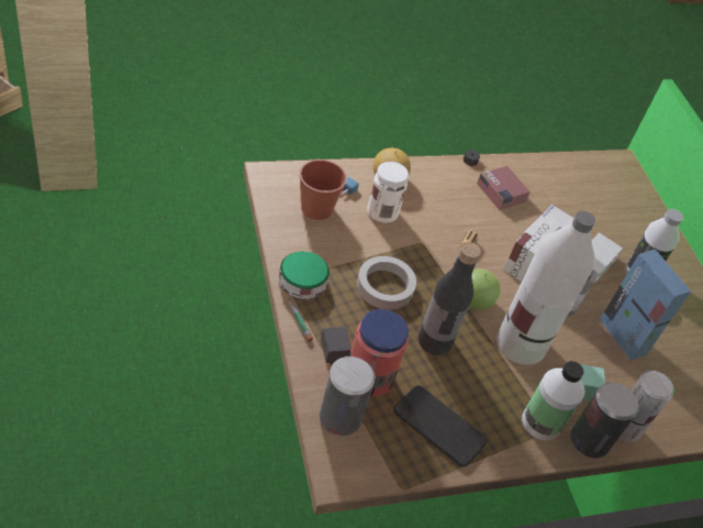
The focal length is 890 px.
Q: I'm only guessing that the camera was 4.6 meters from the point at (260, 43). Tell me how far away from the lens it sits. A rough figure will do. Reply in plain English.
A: Close to 3.3 meters.
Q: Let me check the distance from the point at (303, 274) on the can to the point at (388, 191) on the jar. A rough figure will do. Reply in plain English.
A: 0.2 meters or so.
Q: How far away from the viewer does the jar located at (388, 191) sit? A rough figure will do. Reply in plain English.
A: Somewhere near 1.6 meters.
